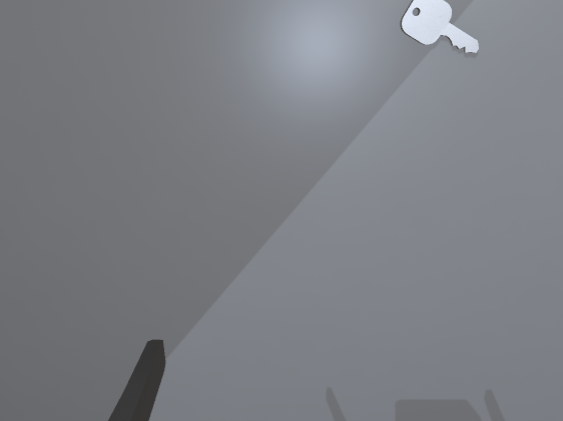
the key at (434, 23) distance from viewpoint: 9 inches
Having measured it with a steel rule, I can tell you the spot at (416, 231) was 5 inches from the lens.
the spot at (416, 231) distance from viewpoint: 5 inches
